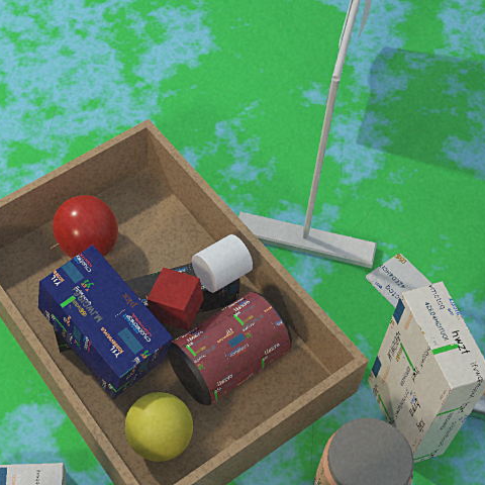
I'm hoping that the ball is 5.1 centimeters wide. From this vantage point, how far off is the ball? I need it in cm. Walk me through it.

Physical size ≈ 6.4 cm
Edge pixels: (125, 426), (192, 426)
Size in pixels = 192 - 125 = 67 px
Focal length ≈ 910 px
Depth = focal length * physical size / size in pixels = 910 * 6.4 / 67 = 86.9 cm
